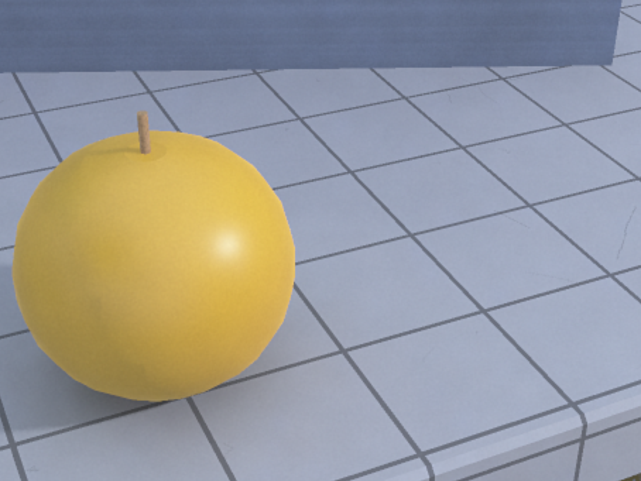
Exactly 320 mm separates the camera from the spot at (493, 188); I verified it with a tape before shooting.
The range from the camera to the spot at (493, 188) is 320 mm.
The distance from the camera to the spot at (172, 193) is 217 mm.
